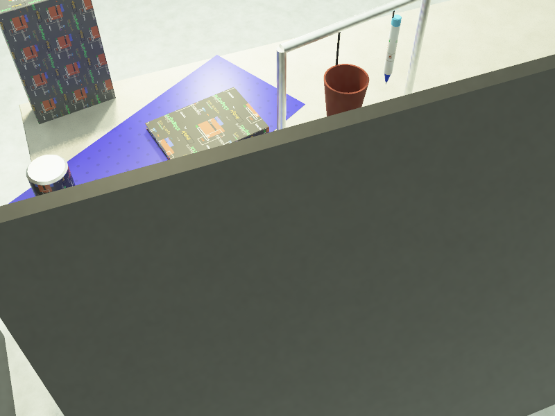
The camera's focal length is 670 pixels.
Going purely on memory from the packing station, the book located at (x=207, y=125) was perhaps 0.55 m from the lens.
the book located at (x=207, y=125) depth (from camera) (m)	1.403
